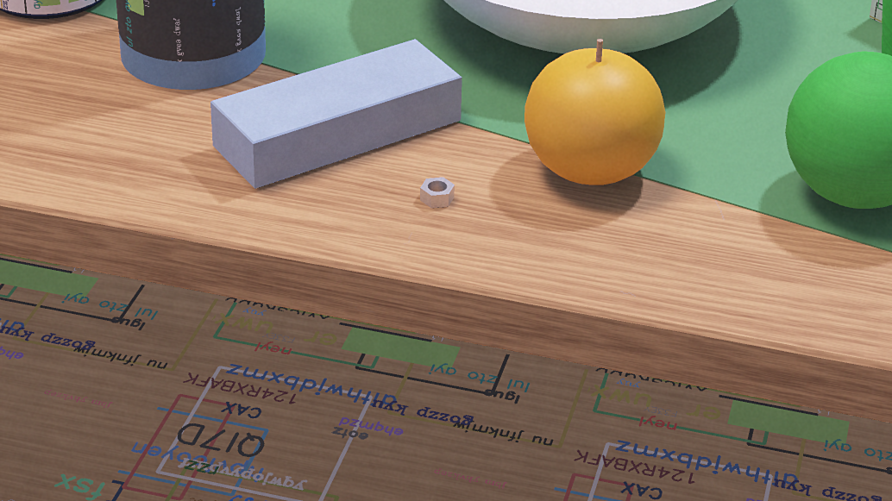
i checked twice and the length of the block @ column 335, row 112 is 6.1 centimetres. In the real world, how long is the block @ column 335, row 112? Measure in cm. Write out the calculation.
True size ≈ 6.1 cm, as given
There's nothing to calculate: the length is 6.1 cm.
